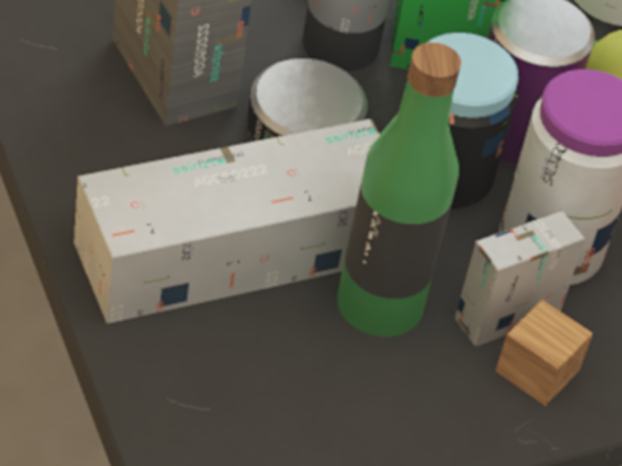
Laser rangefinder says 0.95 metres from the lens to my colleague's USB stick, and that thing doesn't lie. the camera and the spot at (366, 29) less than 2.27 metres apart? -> Yes
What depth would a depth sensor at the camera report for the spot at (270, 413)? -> The camera is 1.34 metres from the spot at (270, 413).
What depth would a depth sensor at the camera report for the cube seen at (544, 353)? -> Depth: 1.35 metres.
